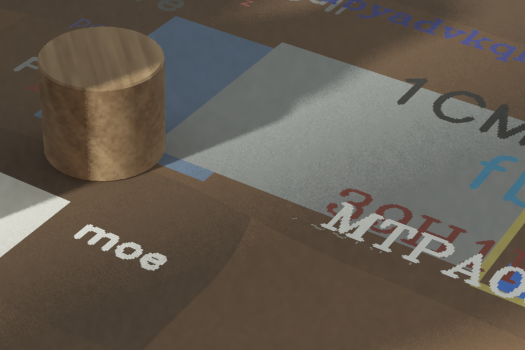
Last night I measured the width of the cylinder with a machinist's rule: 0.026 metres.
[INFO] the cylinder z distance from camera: 0.269 metres
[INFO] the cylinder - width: 0.026 metres
